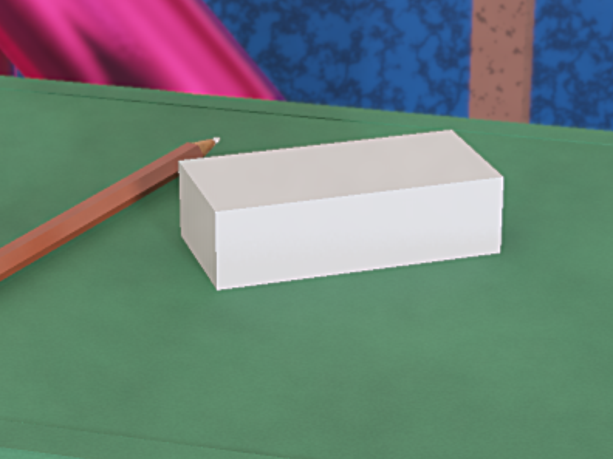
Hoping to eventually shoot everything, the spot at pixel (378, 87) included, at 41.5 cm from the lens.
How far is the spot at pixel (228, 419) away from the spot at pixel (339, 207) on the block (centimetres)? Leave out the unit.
8.6
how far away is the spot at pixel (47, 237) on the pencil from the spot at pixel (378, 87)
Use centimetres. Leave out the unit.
354.7
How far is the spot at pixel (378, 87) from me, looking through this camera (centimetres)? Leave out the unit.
406.8
